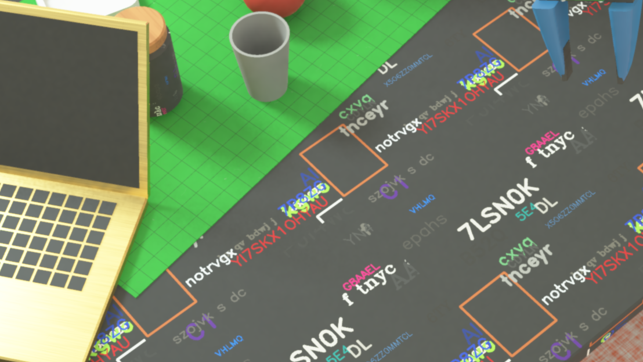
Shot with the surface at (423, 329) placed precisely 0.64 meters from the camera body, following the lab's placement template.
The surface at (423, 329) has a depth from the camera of 0.64 meters.
